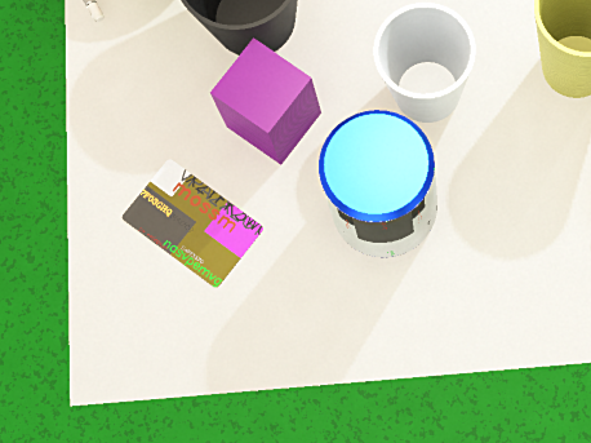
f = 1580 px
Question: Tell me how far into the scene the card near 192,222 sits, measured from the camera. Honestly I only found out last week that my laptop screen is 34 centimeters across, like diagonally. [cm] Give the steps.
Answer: Real size ≈ 8.5 cm
Opposite edges: (145, 187), (240, 258)
Apparent size = √((240 - 145)² + (258 - 187)²) = 119 px
Distance from the camera = focal length · real size / apparent size = 1580 · 8.5 / 119 = 112.9 cm
